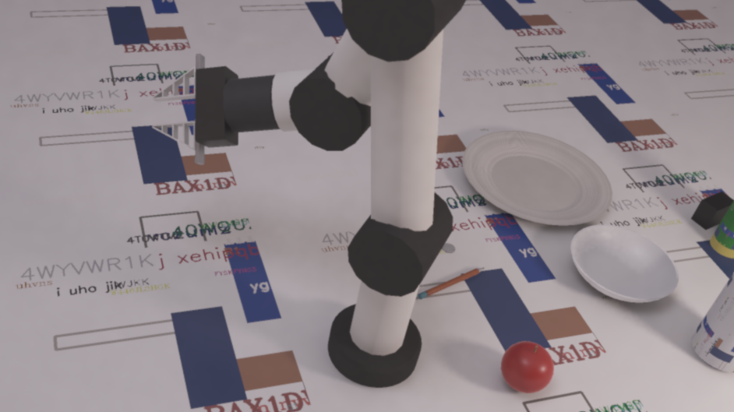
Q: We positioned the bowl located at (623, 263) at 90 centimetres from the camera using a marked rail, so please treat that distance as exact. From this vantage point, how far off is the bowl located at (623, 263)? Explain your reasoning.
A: Distance ≈ 90.0 cm (your figure)
So the depth is 90.0 cm.
